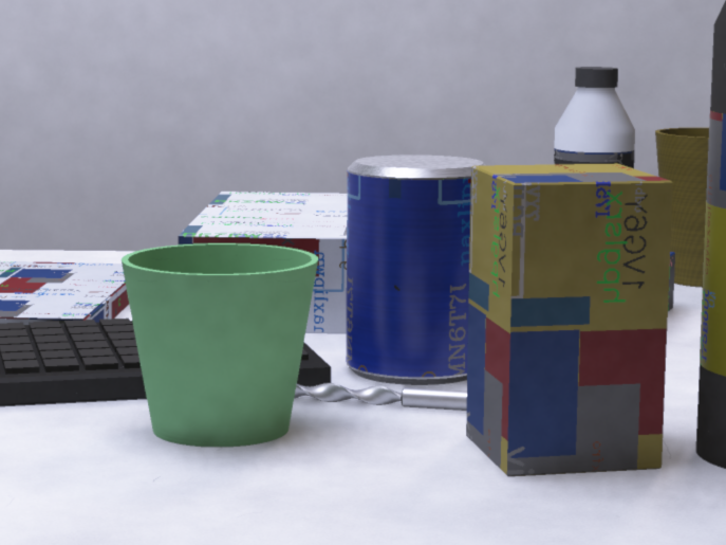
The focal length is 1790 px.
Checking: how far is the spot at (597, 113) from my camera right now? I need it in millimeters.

approximately 1240 mm

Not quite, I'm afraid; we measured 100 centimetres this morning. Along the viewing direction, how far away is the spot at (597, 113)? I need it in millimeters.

1000 mm

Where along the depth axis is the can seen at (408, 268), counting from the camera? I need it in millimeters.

approximately 721 mm

